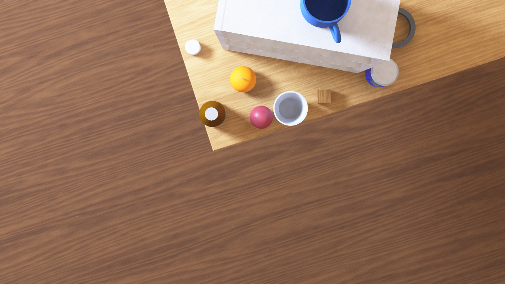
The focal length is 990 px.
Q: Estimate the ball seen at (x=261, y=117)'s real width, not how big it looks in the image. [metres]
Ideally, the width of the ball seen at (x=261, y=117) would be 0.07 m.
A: 0.05
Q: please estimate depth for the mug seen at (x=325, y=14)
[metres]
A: 1.86
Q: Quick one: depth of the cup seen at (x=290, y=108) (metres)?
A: 2.44
